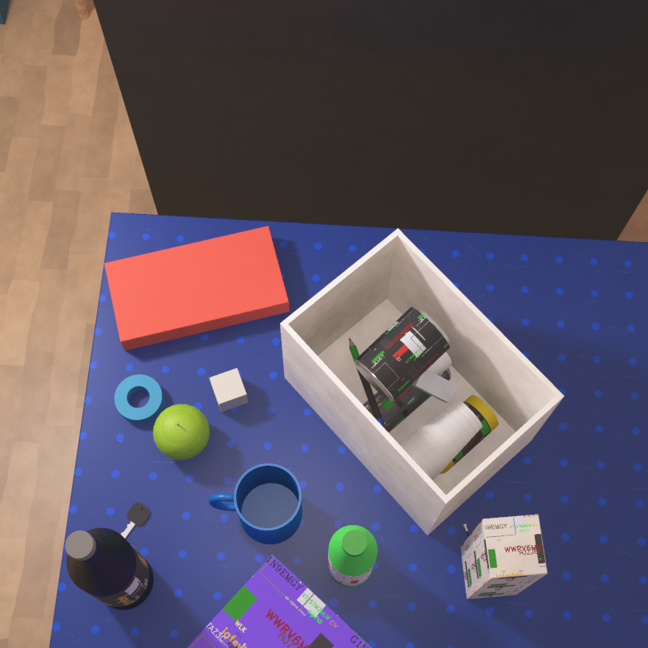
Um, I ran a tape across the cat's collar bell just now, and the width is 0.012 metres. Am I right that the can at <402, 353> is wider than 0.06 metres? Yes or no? Yes
